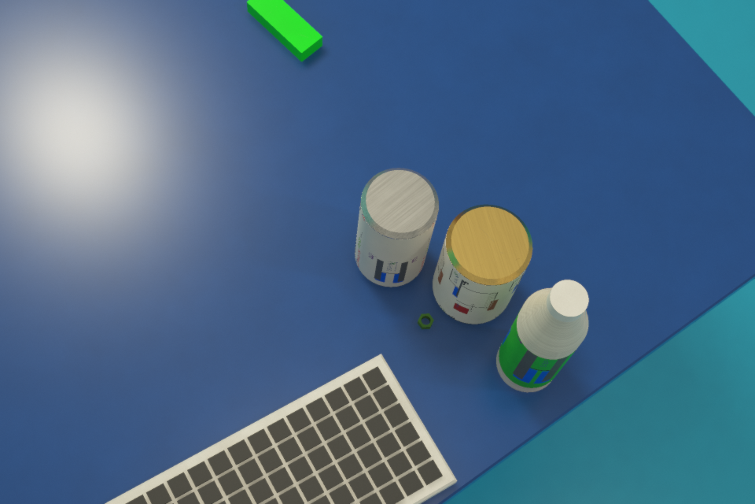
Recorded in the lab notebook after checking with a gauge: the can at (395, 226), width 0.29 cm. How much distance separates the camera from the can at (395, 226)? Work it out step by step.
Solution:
0.29 cm can't be right, so I'll go by the picture.
Physical size ≈ 6.4 cm
Endpoints: (359, 218), (431, 236)
Apparent size = √((431 - 359)² + (236 - 218)²) = 74 px
Focal length ≈ 1090 px
Distance from the camera = focal length × physical size / apparent size = 1090 × 6.4 / 74 = 94.3 cm
